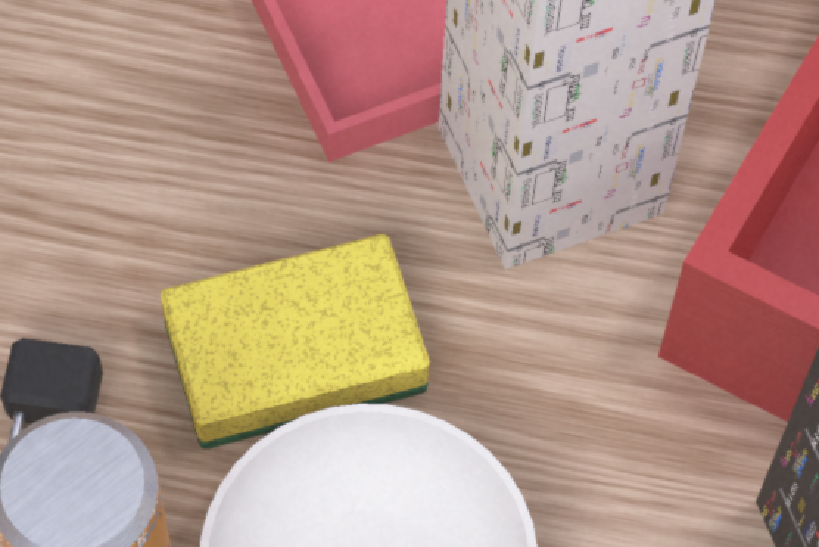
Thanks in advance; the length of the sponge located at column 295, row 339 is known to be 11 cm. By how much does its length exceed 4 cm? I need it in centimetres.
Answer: 7 cm
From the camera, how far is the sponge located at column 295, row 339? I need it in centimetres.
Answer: 109.7 cm
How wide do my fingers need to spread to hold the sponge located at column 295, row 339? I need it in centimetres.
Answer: 7.4 cm
